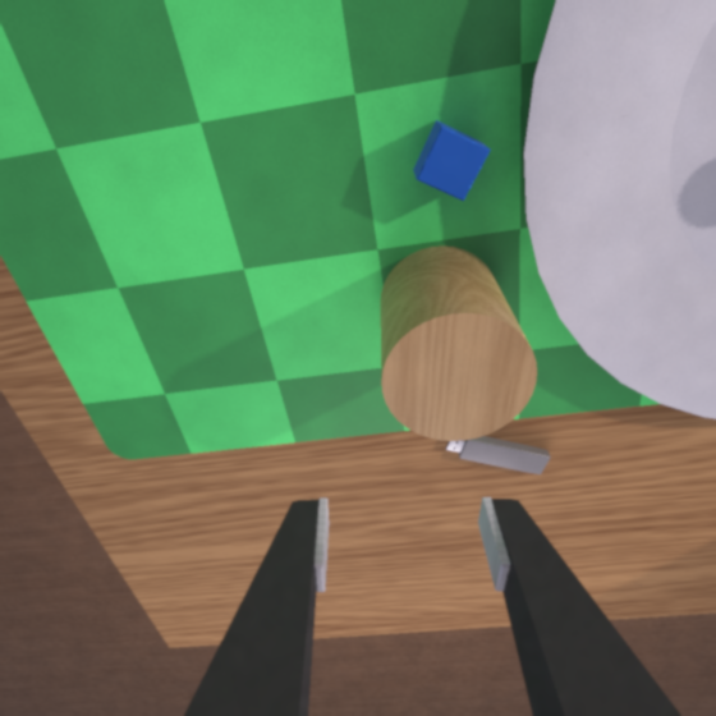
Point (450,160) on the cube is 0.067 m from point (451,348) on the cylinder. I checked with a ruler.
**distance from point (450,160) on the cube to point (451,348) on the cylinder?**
0.067 m

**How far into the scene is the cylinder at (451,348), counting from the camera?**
Depth: 0.161 m.

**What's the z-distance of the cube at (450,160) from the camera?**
0.173 m from the camera.

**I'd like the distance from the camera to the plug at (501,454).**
It's 0.26 m away.

